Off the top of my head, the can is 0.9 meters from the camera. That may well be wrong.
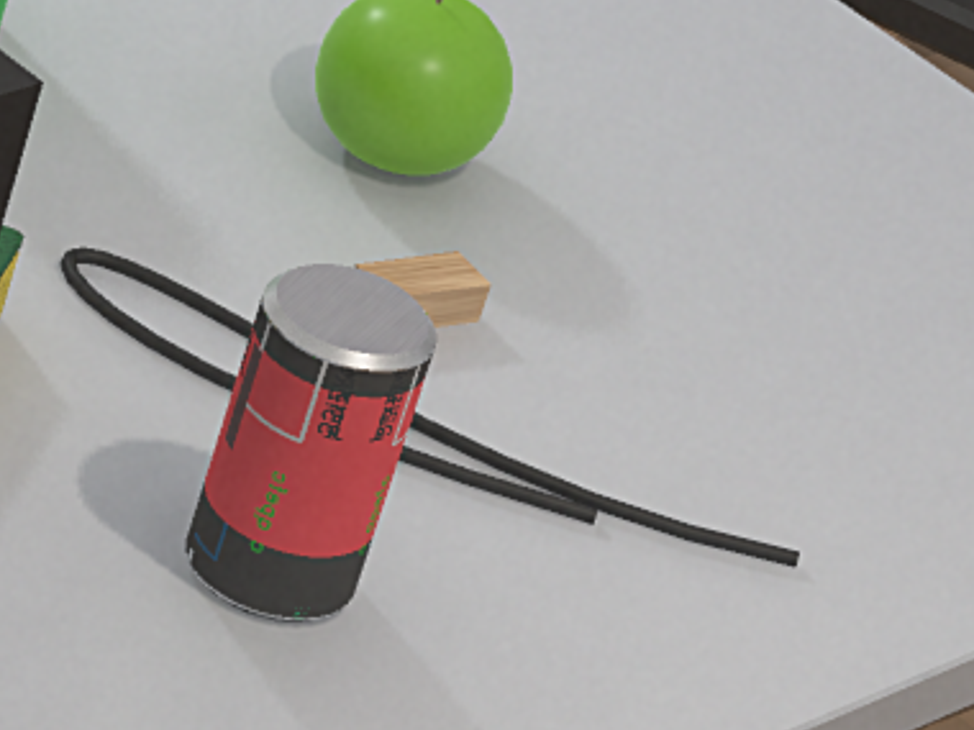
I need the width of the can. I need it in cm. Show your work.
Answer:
Depth: about 261.6 cm
Endpoints: (226, 415), (394, 470)
Span in the image = sqrt((394 - 226)^2 + (470 - 415)^2) = 177 px
Focal length: about 7120 px
Real span = depth * span in the image / focal length = 261.6 * 177 / 7120 = 6.5 cm
